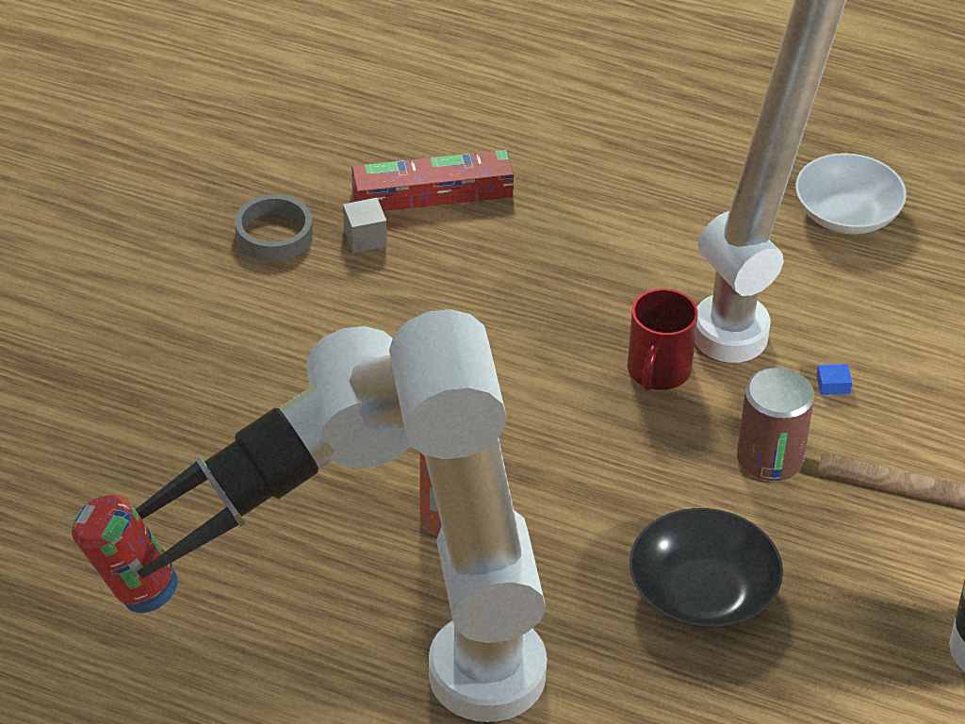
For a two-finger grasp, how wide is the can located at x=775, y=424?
My estimate is 0.07 m.
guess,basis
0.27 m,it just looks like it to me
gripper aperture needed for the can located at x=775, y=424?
Probably around 0.07 m.
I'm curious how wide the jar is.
Looks like 0.06 m.
